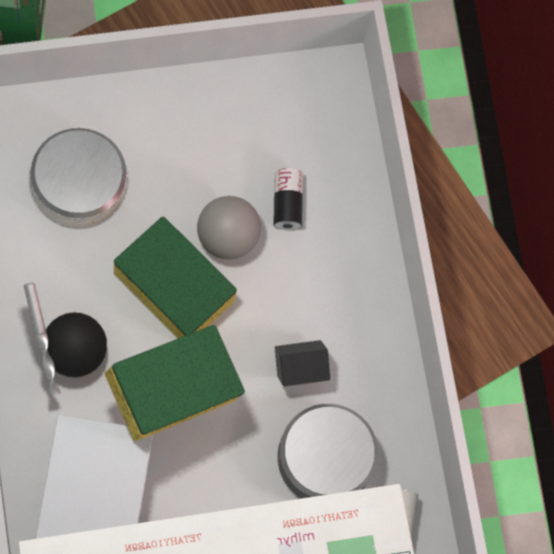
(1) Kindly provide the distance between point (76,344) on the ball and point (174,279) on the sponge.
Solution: The segment joining point (76,344) on the ball and point (174,279) on the sponge has a length of 11 centimetres.
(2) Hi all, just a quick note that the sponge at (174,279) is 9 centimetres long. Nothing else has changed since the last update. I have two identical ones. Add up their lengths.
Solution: That would be 18 centimetres.
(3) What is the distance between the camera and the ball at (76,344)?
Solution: The ball at (76,344) sits 152 centimetres from the camera.
